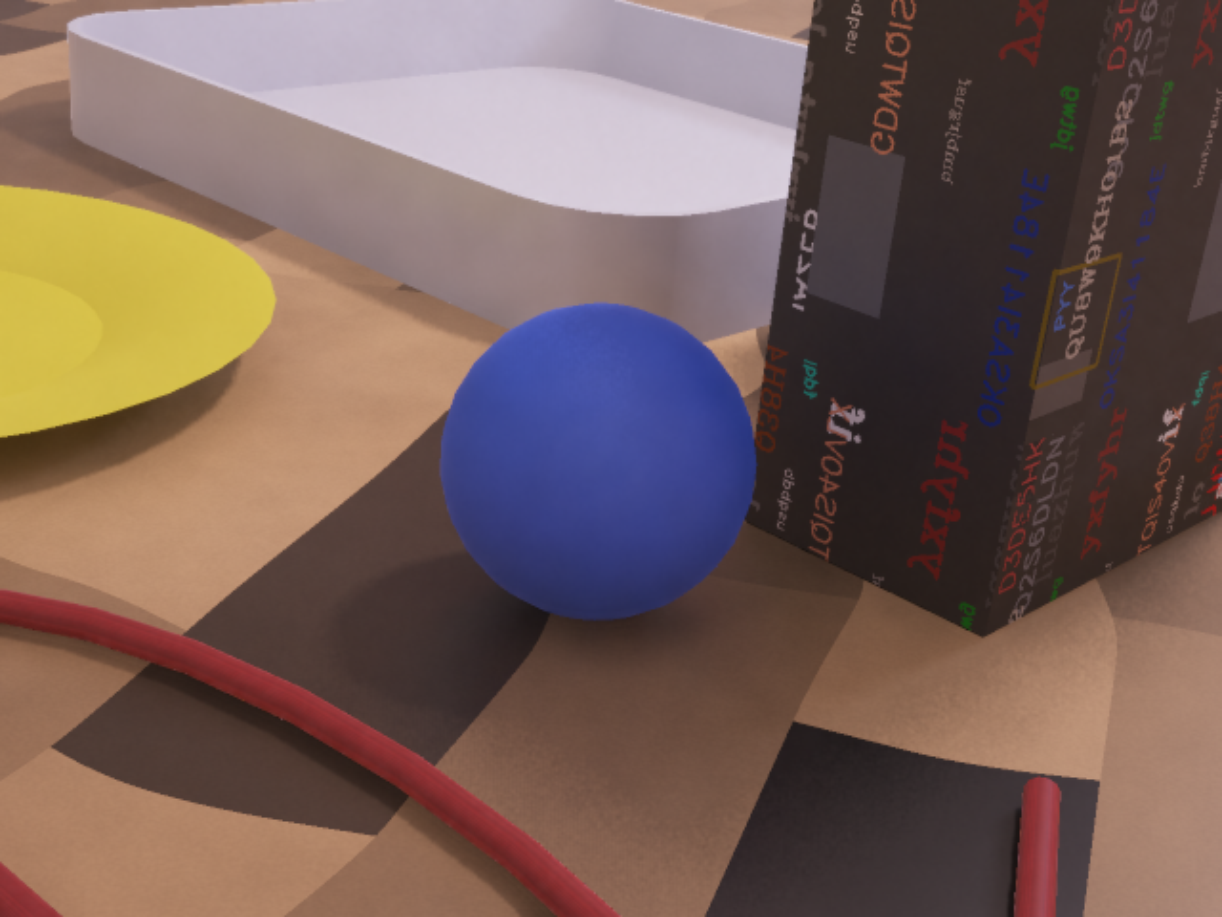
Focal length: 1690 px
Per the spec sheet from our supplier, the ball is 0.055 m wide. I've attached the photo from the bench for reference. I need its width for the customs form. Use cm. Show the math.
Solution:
Real size = 5.5 cm (given)
Answer: 5.5 cm
